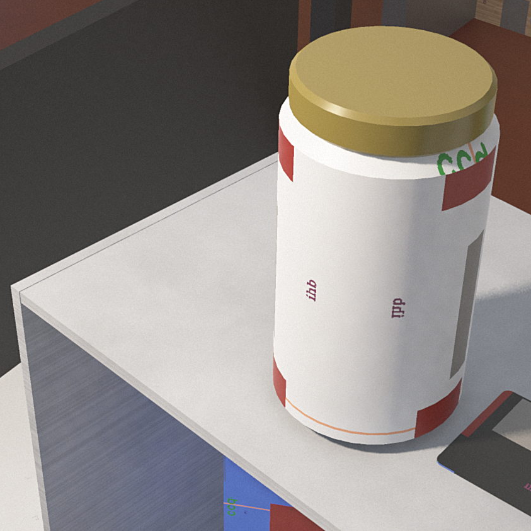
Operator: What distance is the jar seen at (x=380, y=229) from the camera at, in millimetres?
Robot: Roughly 406 millimetres.
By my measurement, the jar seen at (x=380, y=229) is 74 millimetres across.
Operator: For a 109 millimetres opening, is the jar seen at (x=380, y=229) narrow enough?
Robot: Yes.
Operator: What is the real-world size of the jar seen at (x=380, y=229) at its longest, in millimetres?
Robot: Roughly 156 millimetres.
